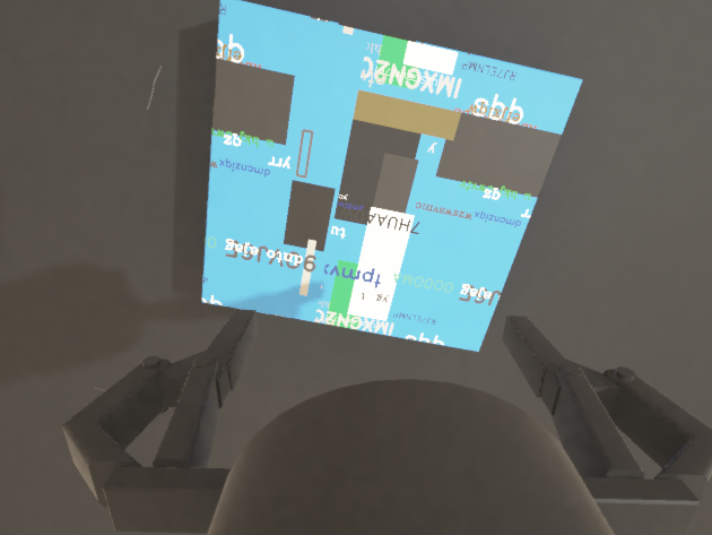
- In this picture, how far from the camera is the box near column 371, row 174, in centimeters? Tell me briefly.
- Depth: 22.8 cm.
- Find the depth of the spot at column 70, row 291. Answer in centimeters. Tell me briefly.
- I'd estimate 30.5 cm.
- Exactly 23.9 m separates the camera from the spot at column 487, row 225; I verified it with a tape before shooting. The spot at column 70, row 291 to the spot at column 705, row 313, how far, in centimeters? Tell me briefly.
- About 47.6 cm.
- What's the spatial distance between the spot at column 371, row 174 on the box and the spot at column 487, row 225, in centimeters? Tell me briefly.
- Just about 7.4 cm.
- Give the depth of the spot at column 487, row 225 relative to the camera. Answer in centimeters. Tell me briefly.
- About 23.9 cm, going by the photo. Is 23.9 m a typo?
